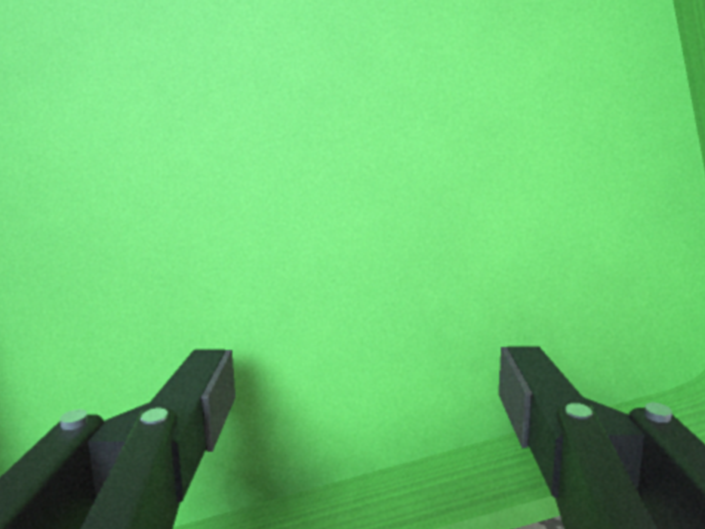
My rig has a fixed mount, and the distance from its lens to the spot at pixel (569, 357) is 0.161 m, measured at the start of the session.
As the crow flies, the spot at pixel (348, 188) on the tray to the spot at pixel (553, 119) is 0.058 m.
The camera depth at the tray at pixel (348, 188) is 0.152 m.
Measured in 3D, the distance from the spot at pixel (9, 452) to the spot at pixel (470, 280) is 0.131 m.
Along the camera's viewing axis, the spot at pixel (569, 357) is 0.161 m out.
